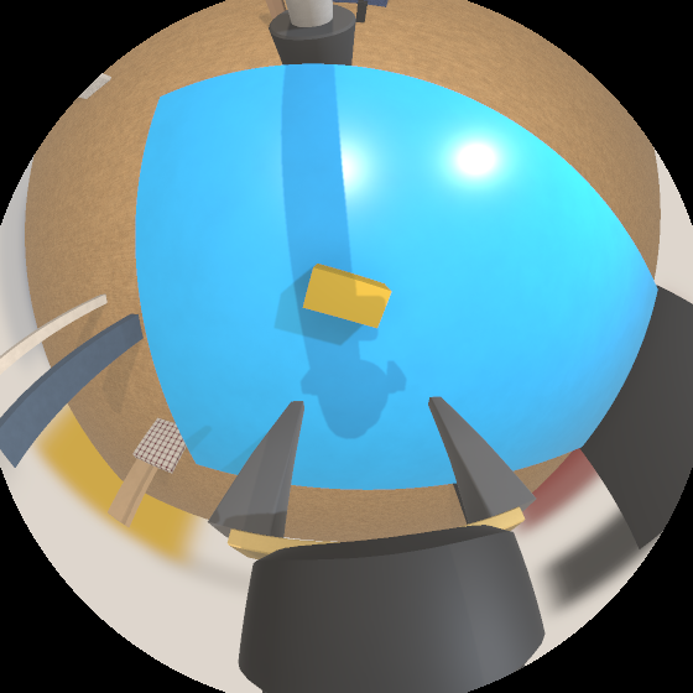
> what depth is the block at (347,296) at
178 mm.
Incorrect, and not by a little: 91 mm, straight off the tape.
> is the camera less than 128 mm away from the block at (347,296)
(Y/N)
Y.
